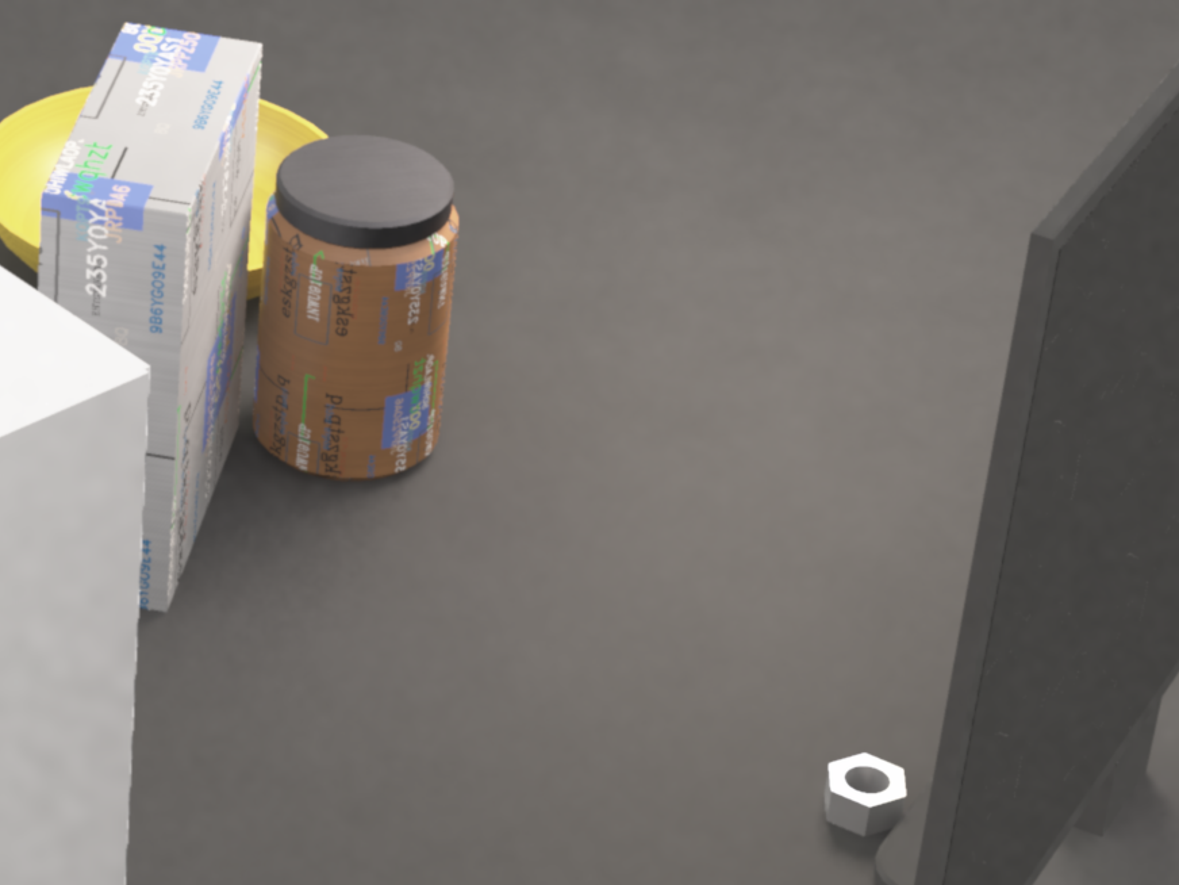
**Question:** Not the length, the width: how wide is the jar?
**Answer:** About 0.09 m.

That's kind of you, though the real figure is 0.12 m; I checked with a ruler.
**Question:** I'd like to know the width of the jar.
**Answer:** 0.12 m wide.

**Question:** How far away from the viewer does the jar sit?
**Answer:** It's 2.83 m away.

